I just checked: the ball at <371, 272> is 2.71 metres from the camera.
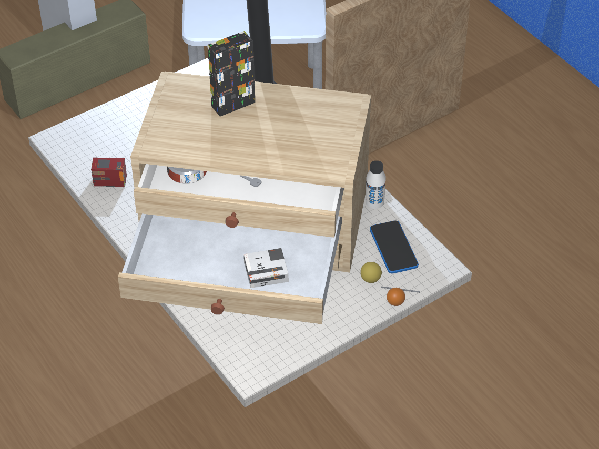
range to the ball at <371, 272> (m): 2.71
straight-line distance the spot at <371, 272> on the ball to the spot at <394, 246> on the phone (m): 0.11
